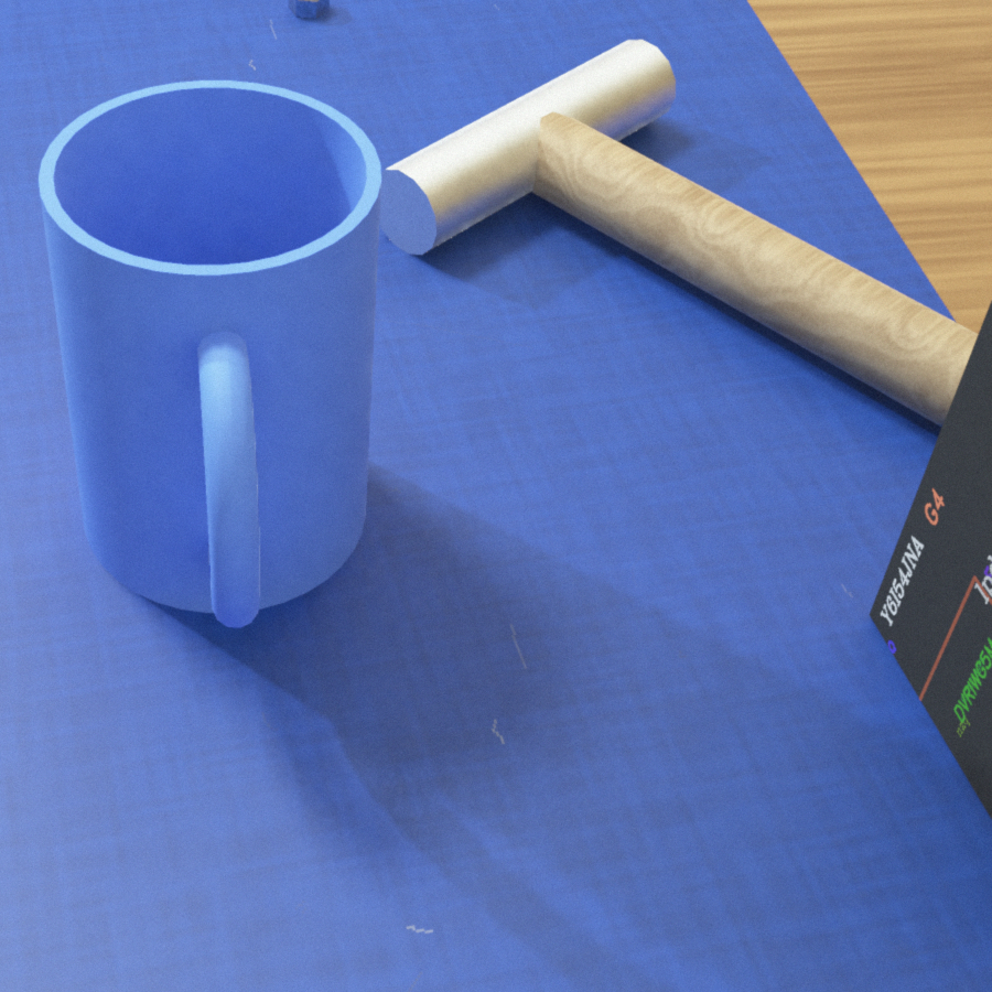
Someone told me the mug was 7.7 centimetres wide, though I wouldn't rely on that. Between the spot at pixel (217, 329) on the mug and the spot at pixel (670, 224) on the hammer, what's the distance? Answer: 18.7 centimetres
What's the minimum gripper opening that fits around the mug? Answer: 6.7 centimetres
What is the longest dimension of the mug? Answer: 12 centimetres
